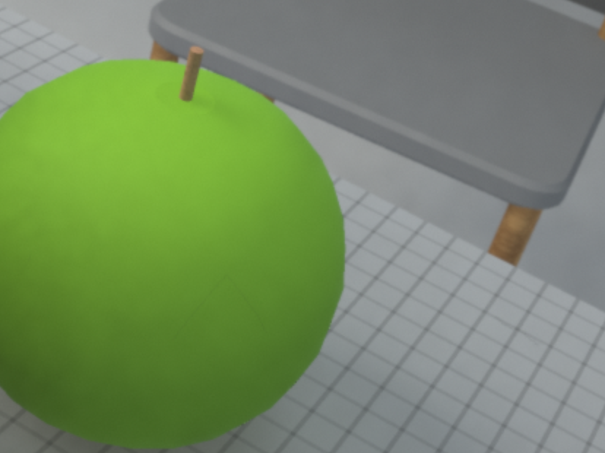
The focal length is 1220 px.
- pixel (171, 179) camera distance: 8 inches
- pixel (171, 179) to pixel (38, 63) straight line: 7 inches
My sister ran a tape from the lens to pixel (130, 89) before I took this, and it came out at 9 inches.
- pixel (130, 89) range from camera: 9 inches
